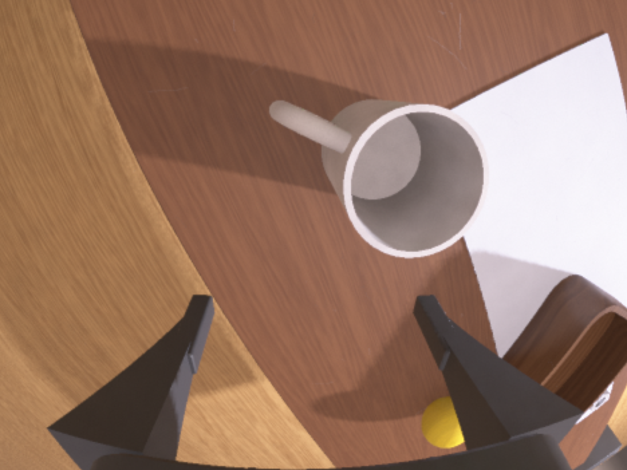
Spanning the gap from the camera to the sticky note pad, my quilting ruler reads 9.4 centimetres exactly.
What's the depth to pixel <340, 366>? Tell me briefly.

Looks like 28.5 centimetres.

